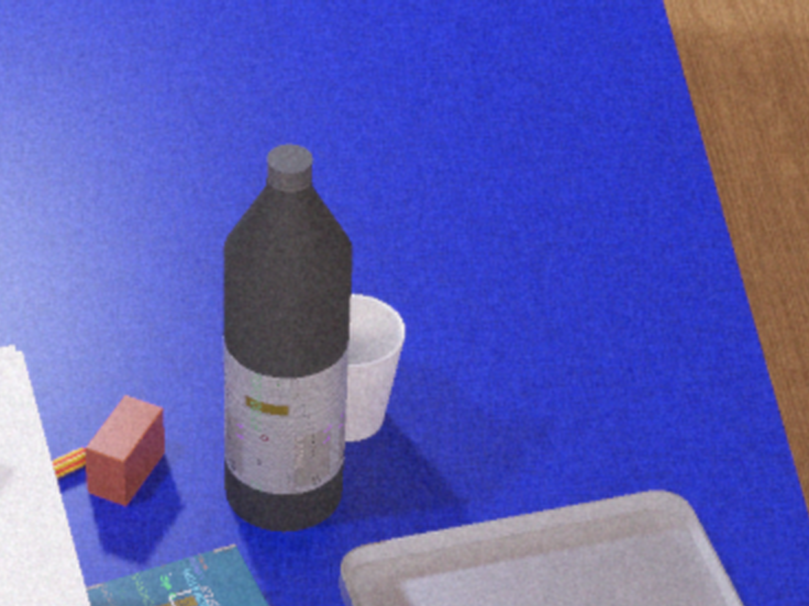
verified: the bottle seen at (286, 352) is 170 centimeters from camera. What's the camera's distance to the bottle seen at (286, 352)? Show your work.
Depth = 170.0 cm (given)
Answer: 170.0 cm
